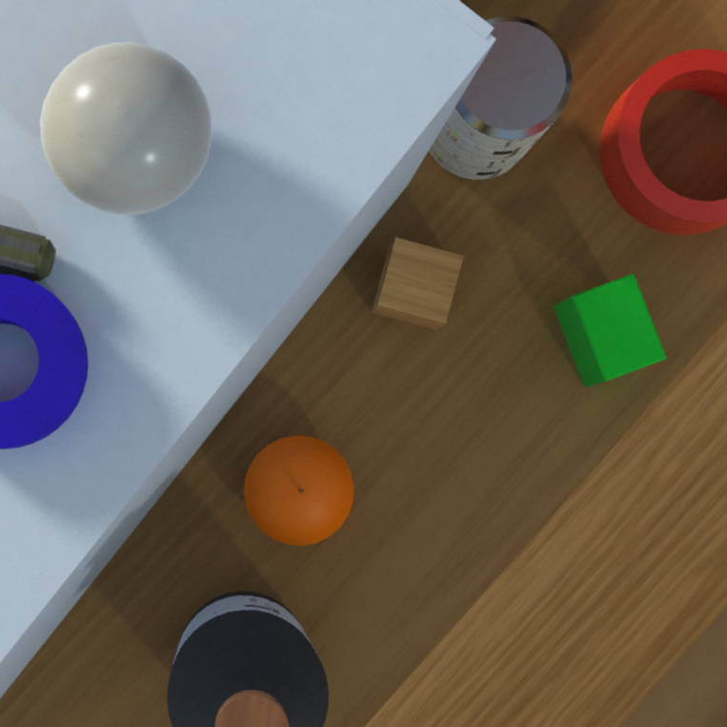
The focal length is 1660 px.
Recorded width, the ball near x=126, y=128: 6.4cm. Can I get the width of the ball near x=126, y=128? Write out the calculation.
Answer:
Real span = 6.4 cm, as given
Answer: 6.4 cm
